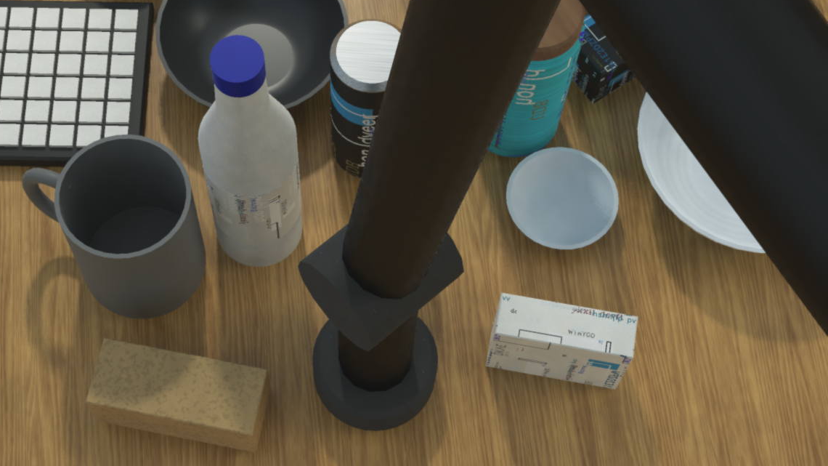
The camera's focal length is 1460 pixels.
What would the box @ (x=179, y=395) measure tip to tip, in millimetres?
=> about 111 mm
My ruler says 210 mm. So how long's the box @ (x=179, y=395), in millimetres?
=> 210 mm
